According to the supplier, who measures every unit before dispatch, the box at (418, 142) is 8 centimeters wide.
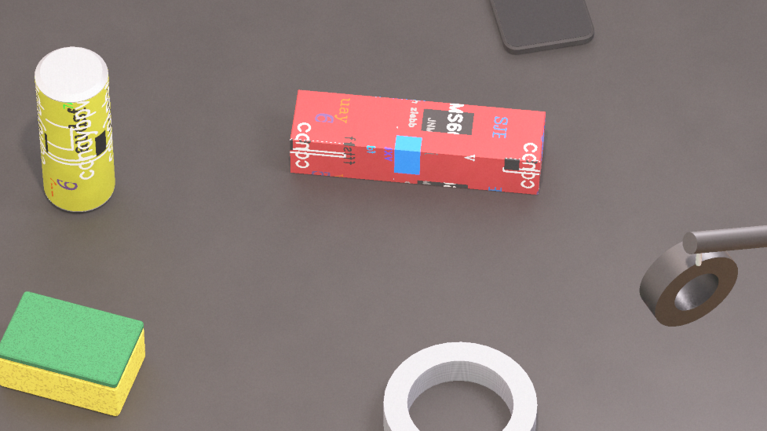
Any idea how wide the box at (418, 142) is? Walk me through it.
Actual size = 8.0 cm (given)
There's nothing to calculate: the width is 8.0 cm.
